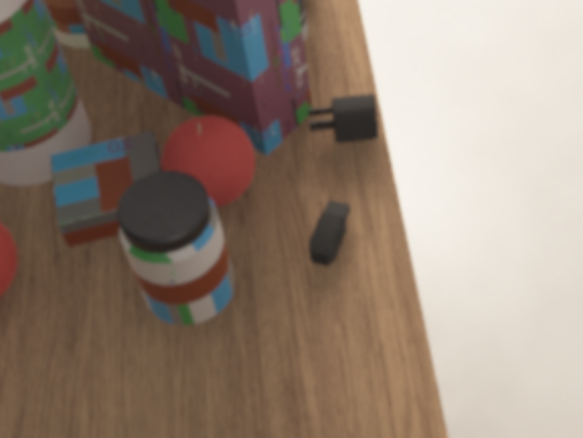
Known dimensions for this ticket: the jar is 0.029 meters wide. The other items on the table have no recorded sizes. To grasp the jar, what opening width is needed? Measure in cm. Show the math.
Physical span ≈ 2.9 cm (given)
There's nothing to calculate: the width is 2.9 cm.
